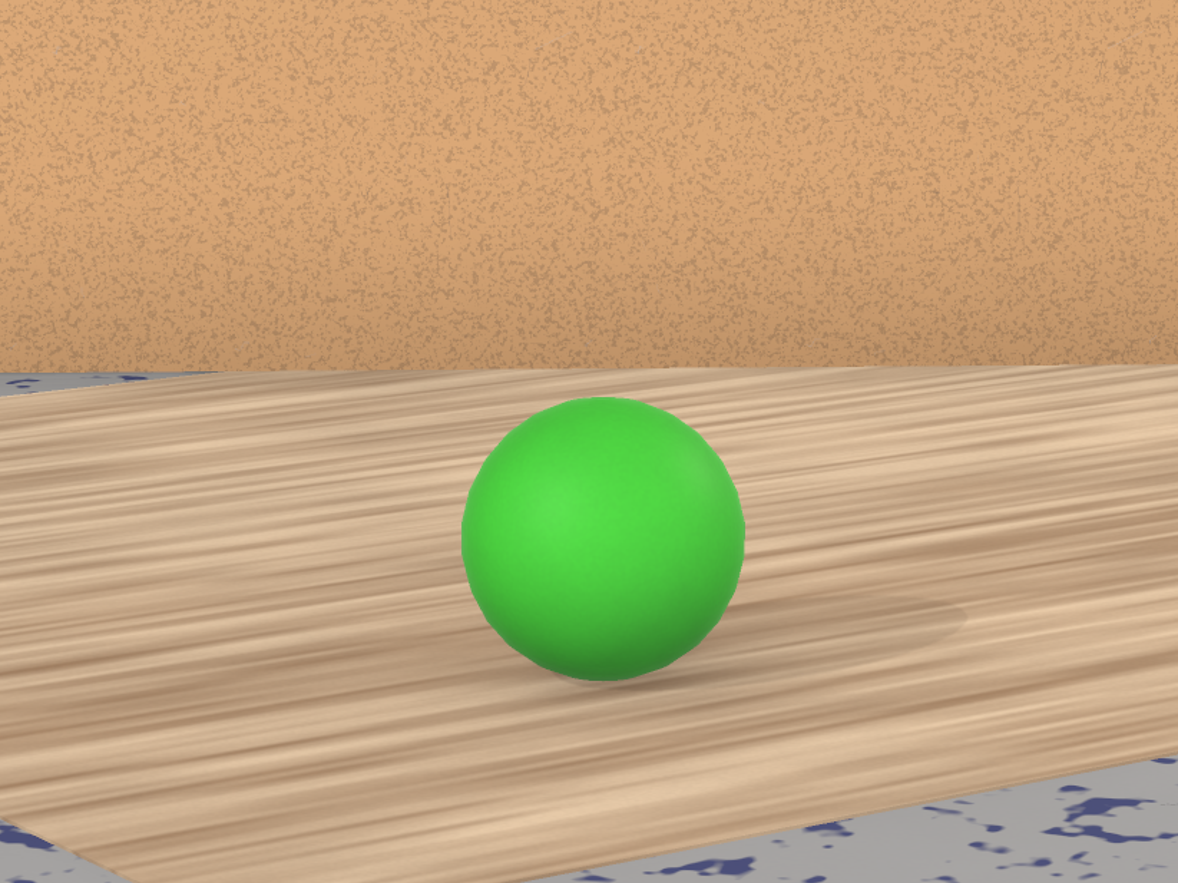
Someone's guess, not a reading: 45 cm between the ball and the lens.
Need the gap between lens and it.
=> 62.2 cm
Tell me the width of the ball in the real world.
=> 3.9 cm
